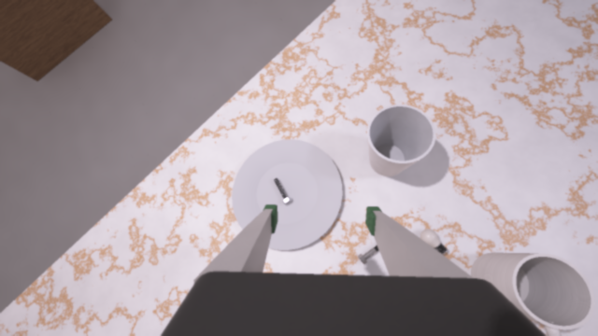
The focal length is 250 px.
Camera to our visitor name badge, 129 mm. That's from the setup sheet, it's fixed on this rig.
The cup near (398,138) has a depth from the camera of 378 mm.
